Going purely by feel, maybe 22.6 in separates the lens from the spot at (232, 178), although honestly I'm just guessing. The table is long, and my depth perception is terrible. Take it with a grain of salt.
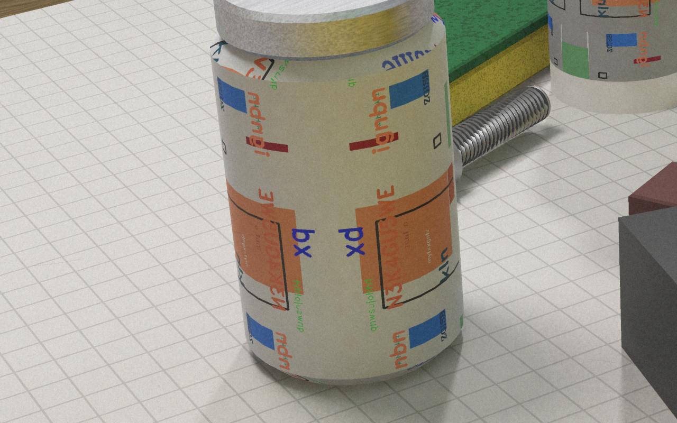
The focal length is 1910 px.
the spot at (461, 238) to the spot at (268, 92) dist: 6.2 in.
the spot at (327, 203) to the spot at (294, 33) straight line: 2.2 in.
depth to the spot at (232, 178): 24.2 in.
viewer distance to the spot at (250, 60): 23.2 in.
